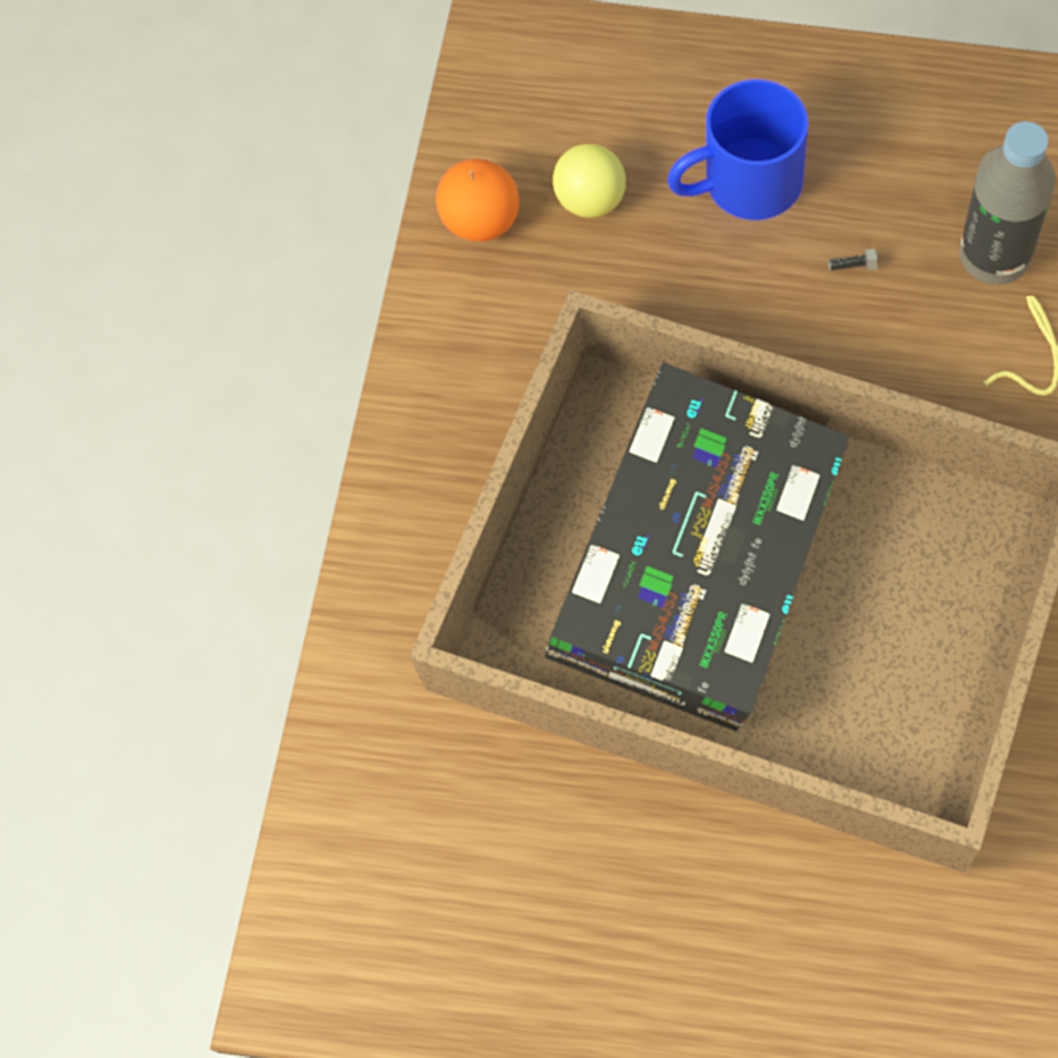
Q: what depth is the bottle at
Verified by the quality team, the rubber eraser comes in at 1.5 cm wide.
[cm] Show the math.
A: Physical size ≈ 5.6 cm
Opposite edges: (972, 193), (1046, 212)
Size in pixels = sqrt((1046 - 972)^2 + (212 - 193)^2) = 76 px
Focal length ≈ 1780 px
Distance from the camera = focal length * physical size / size in pixels = 1780 * 5.6 / 76 = 131.2 cm
